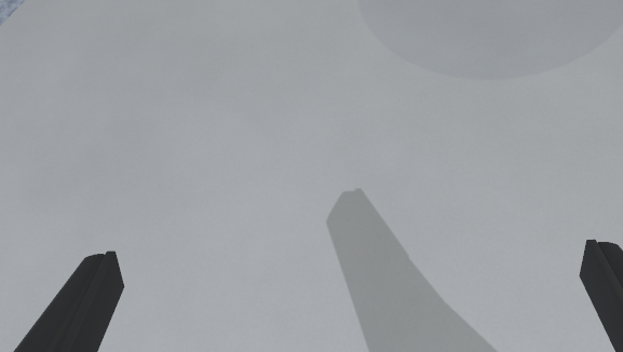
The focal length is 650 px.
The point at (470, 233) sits 18.5 centimeters from the camera.
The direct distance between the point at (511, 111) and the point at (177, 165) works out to 11.1 centimeters.
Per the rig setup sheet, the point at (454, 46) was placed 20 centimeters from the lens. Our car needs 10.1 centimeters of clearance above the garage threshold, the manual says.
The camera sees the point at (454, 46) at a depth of 20 centimeters.
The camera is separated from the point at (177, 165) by 20.1 centimeters.
